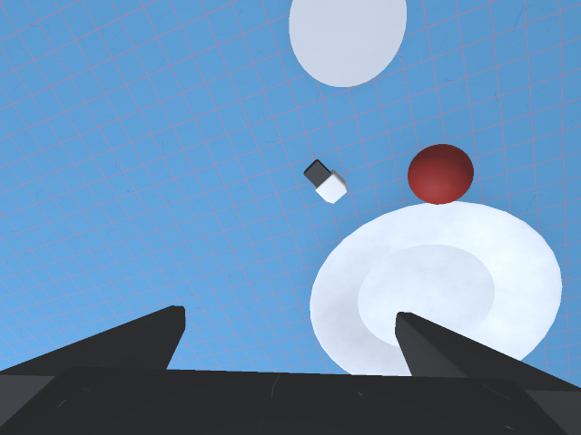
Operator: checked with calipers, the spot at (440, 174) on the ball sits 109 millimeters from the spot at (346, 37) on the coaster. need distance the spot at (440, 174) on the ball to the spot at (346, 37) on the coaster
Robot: 109 millimeters
